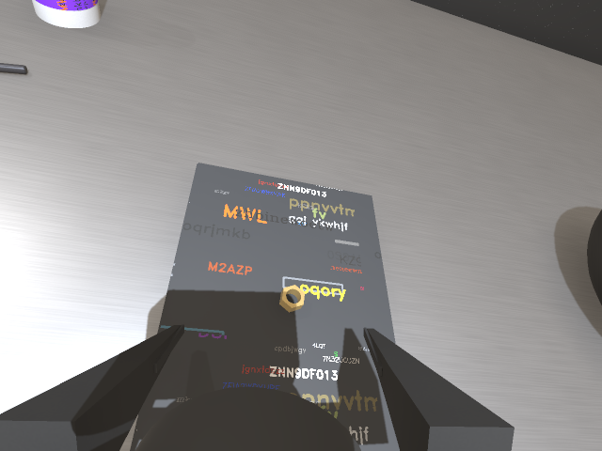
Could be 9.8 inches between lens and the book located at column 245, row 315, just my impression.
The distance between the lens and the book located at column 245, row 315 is 7.7 inches.
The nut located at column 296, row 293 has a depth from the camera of 8.2 inches.
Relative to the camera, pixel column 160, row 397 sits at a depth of 6.4 inches.
